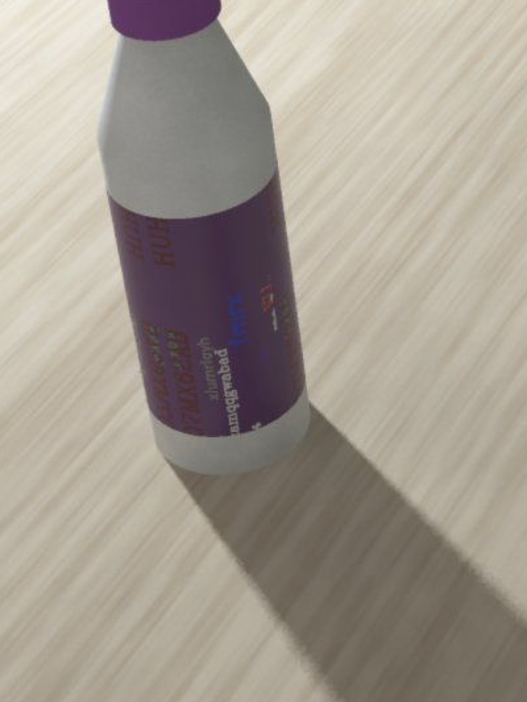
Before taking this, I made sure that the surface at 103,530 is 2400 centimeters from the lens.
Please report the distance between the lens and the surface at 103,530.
It looks closer to 61.9 centimeters, so I'd double-check that 2400 centimeters.
